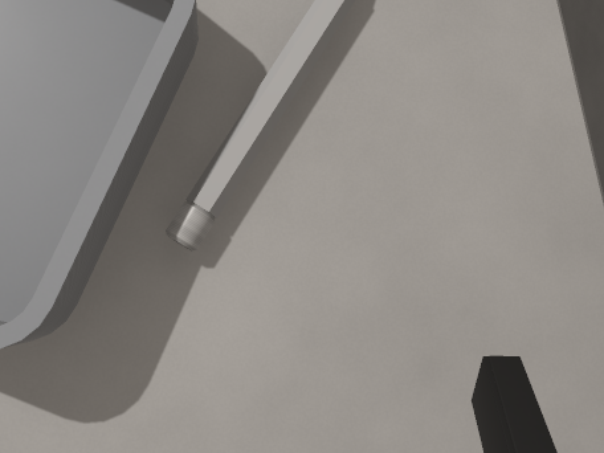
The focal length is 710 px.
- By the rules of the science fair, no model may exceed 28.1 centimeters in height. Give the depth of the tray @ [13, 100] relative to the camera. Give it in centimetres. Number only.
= 19.7
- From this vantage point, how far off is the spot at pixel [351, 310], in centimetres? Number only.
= 20.6
